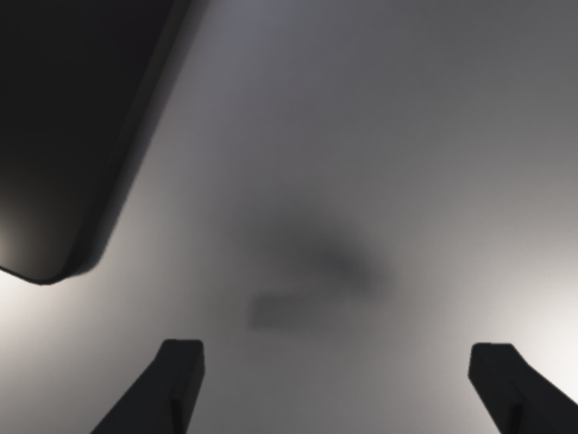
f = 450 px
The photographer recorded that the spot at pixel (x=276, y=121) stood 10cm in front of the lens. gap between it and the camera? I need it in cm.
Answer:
10cm
